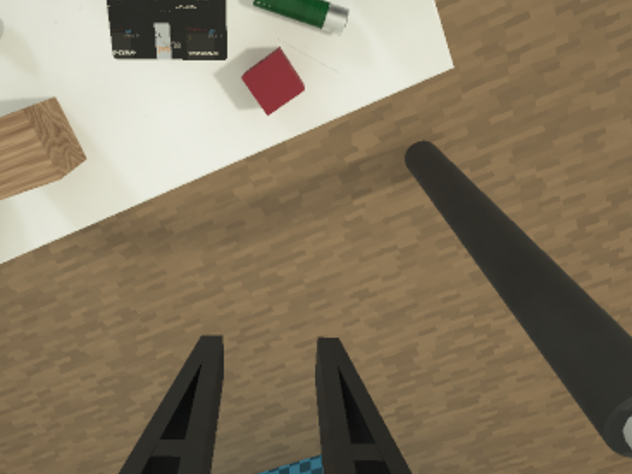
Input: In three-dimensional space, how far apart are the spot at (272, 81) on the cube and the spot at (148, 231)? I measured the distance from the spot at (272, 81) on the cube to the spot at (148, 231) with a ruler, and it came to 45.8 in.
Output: It comes to 45.8 in.
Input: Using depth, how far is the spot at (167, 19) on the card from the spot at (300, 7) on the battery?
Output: 3.8 in
